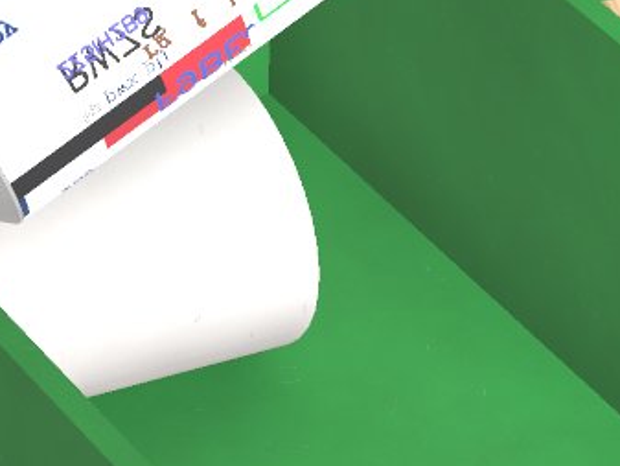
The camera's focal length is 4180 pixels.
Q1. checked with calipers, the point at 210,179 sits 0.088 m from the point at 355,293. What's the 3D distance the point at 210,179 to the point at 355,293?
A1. It comes to 0.088 m.

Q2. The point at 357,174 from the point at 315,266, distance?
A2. It comes to 0.103 m.

